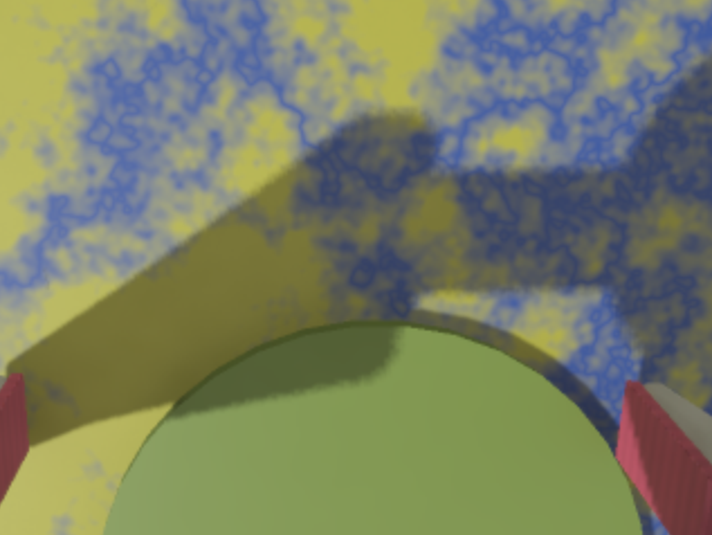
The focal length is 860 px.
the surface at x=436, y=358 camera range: 139 mm
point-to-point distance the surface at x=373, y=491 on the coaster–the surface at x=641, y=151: 69 mm
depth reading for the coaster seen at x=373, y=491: 141 mm
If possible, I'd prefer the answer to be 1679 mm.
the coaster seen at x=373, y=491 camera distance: 141 mm
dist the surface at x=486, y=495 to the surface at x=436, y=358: 24 mm
